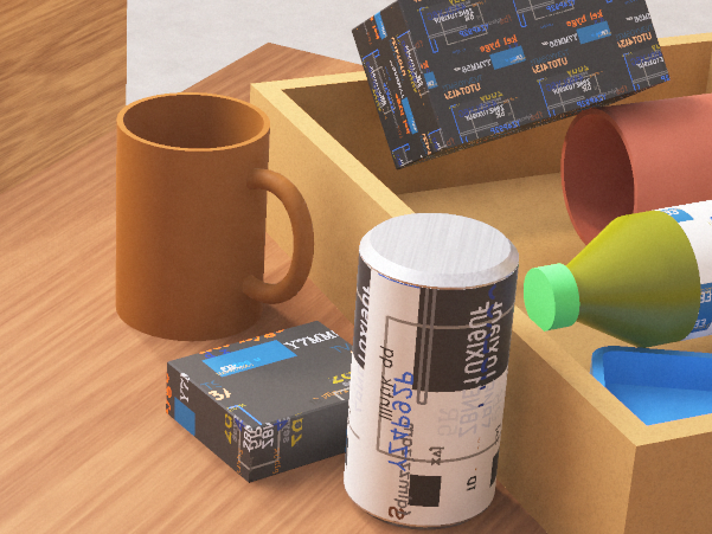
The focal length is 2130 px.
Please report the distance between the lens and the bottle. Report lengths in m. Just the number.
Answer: 0.985
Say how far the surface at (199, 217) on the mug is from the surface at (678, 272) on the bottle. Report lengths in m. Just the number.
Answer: 0.227
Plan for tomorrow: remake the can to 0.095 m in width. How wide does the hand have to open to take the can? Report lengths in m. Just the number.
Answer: 0.065
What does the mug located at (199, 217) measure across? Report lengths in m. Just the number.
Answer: 0.098
